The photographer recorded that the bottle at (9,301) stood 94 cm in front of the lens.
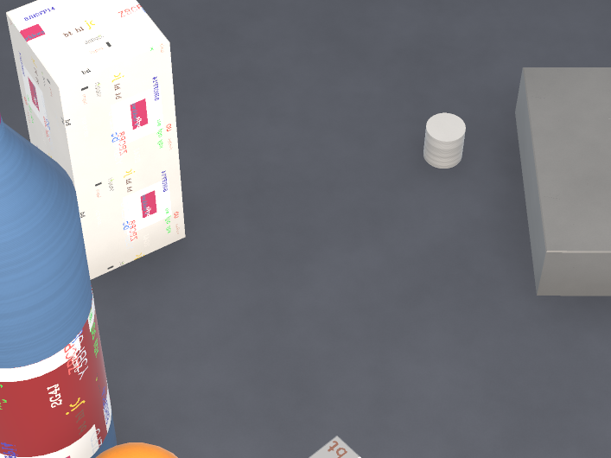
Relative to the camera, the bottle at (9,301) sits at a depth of 94 cm.
